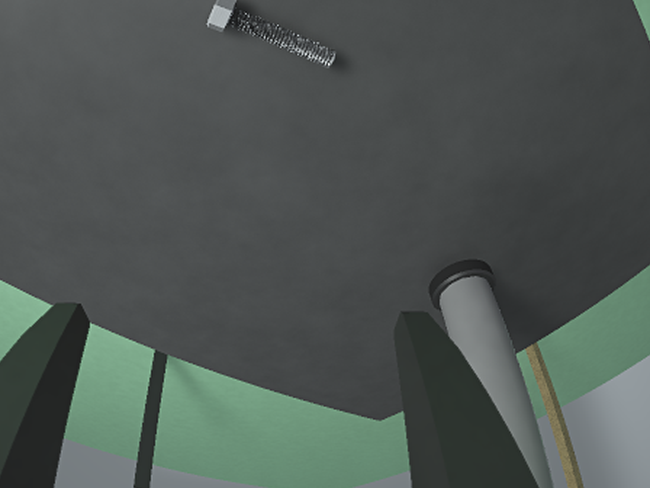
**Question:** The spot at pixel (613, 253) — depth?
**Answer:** 539 mm

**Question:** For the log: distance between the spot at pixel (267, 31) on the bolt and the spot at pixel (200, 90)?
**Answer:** 81 mm

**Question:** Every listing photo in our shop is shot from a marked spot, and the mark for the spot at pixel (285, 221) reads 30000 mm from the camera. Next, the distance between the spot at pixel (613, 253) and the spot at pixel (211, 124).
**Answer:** 590 mm

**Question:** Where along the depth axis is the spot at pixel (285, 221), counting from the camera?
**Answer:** 30000 mm can't be right. It looks like about 433 mm.

